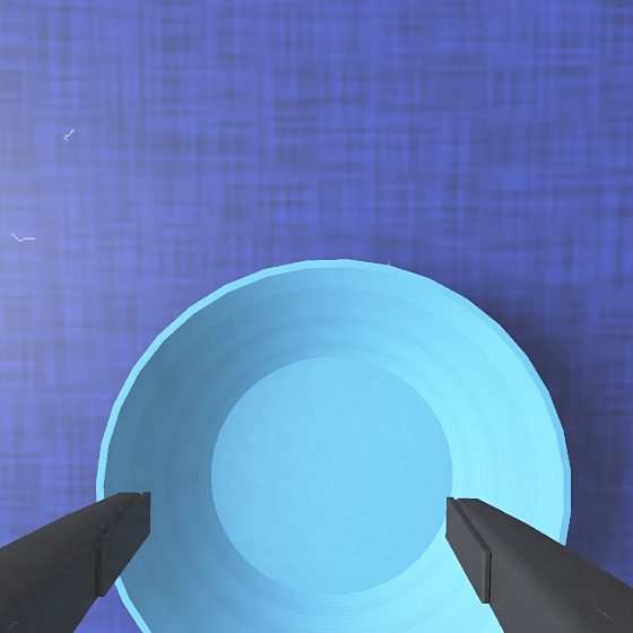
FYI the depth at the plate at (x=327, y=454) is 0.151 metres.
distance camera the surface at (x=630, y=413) It's 0.154 metres away.
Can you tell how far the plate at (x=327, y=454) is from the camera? You said it's 0.151 metres.
